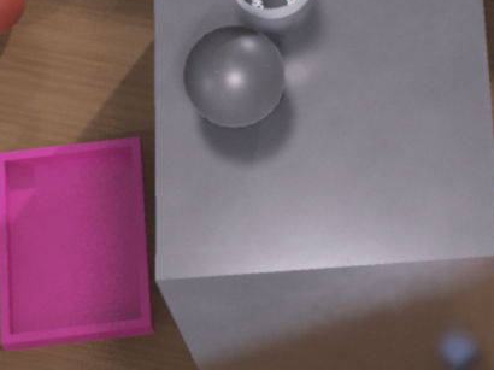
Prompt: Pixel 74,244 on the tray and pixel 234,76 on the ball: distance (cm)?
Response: The 3D distance between pixel 74,244 on the tray and pixel 234,76 on the ball comes to 38 cm.

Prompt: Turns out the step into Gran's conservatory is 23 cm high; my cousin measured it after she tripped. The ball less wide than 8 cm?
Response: yes

